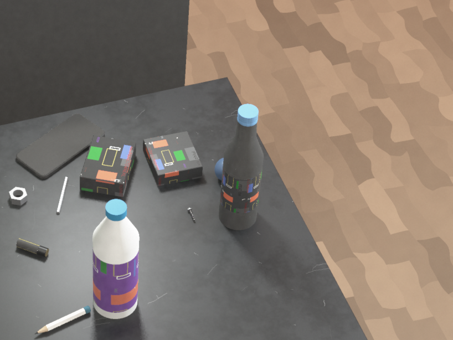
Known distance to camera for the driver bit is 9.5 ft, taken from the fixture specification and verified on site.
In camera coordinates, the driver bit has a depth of 9.5 ft.
